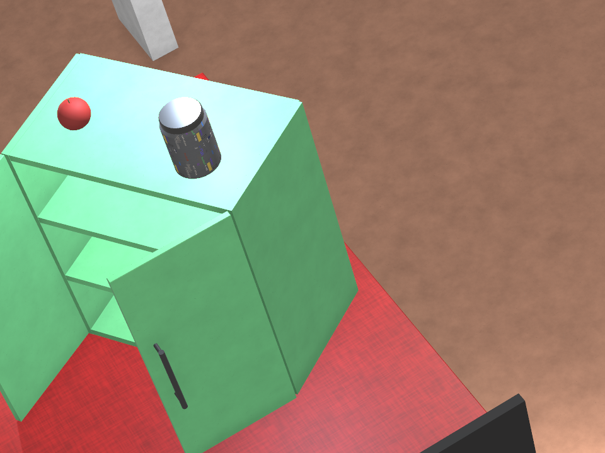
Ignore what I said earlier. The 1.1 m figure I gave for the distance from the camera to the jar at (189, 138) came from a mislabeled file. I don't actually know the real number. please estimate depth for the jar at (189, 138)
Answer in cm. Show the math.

True size ≈ 8.3 cm
Edge pixels: (166, 146), (211, 129)
Size in pixels = √((211 − 166)² + (146 − 129)²) = 48 px
Focal length ≈ 1900 px
Depth = focal length × true size ÷ size in pixels = 1900 × 8.3 ÷ 48 = 328.5 cm
